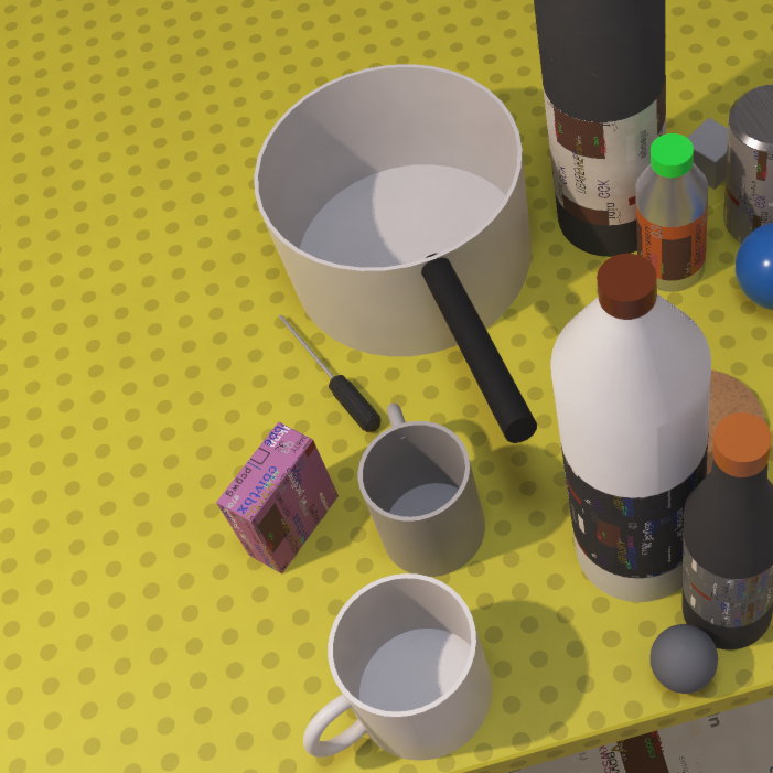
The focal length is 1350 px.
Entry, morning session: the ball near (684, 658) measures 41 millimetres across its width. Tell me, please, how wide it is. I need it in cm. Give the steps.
Actual span = 4.1 cm, as given
Answer: 4.1 cm
